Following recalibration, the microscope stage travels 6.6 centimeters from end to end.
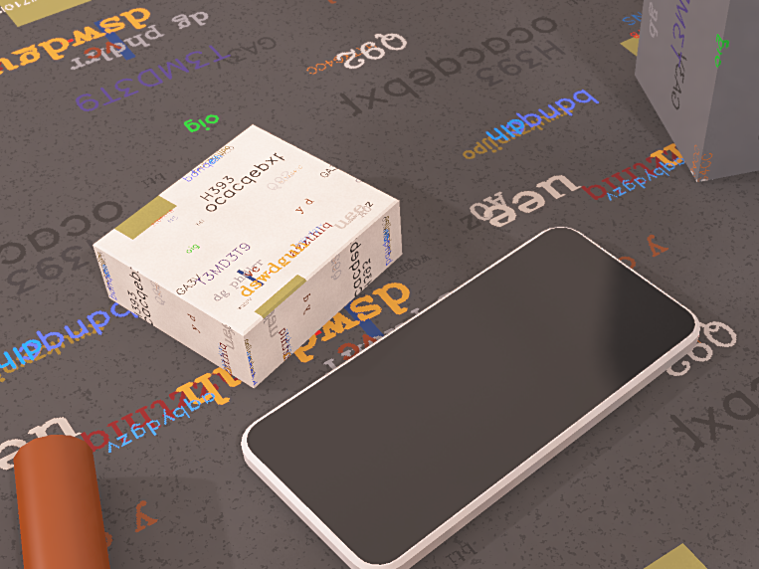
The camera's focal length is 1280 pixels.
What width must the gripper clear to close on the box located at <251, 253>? 8.9 centimeters.
